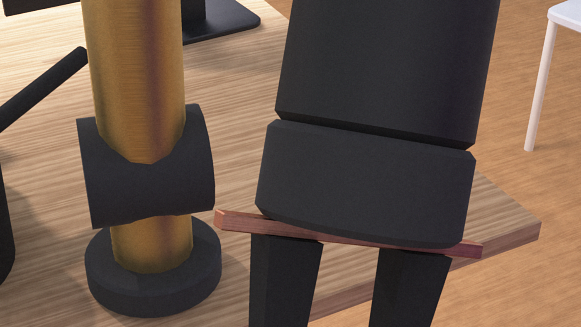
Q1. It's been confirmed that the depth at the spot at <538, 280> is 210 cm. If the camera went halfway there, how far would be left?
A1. That comes to 105 cm.

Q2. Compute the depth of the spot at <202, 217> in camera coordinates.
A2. The camera is 94.4 cm from the spot at <202, 217>.

